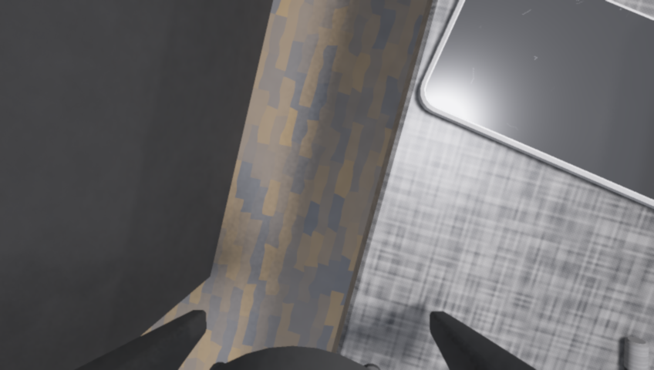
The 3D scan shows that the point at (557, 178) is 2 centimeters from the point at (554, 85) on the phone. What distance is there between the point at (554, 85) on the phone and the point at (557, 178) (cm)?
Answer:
2
